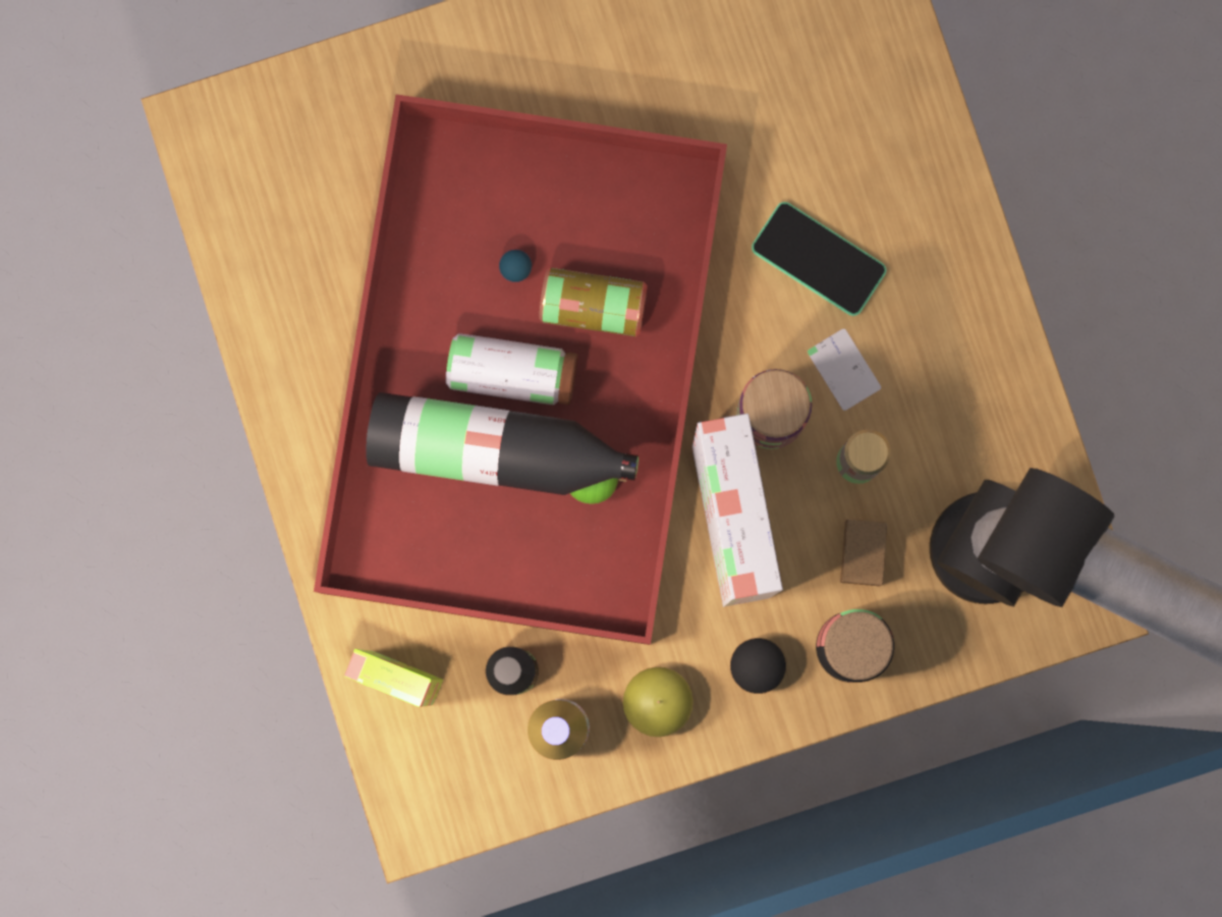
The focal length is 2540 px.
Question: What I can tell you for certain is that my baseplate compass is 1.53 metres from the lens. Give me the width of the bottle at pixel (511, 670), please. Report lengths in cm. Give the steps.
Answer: Depth ≈ 289.8 cm
Edges: (486, 670), (538, 670)
Apparent size = 538 − 486 = 52 px
Real size = depth × apparent size / focal length = 289.8 × 52 / 2540 = 5.9 cm
